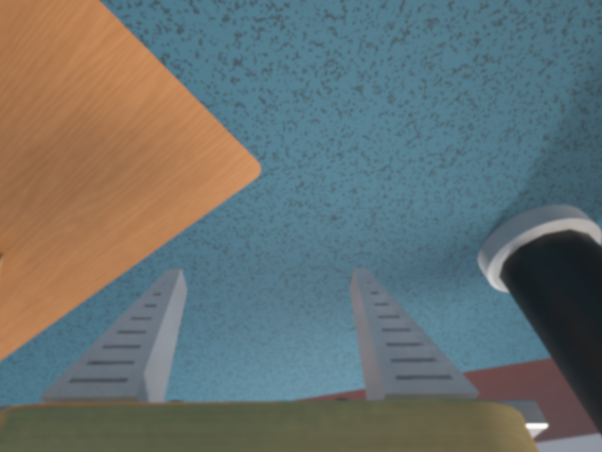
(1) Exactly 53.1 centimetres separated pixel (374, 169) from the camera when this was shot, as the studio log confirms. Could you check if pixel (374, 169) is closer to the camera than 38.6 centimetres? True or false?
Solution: False
